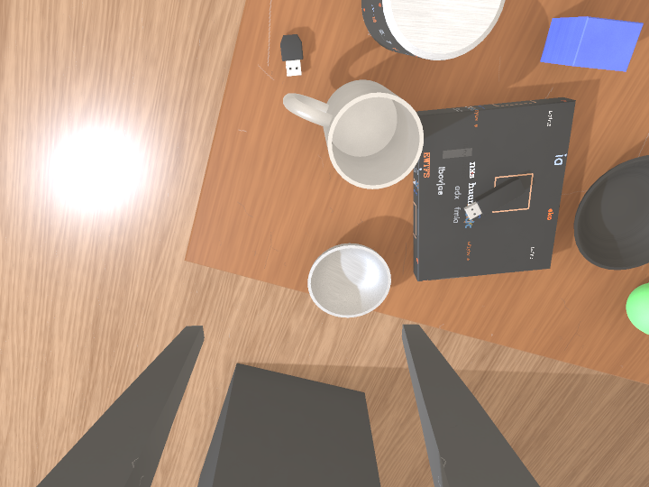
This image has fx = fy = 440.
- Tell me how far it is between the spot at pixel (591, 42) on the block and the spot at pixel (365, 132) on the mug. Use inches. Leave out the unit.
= 7.1
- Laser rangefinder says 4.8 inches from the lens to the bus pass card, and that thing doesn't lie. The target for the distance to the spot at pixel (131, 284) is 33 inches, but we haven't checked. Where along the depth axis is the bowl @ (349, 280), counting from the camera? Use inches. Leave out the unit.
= 18.1
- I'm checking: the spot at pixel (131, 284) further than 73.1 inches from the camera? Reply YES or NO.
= NO
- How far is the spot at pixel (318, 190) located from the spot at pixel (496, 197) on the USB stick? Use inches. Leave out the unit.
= 6.4
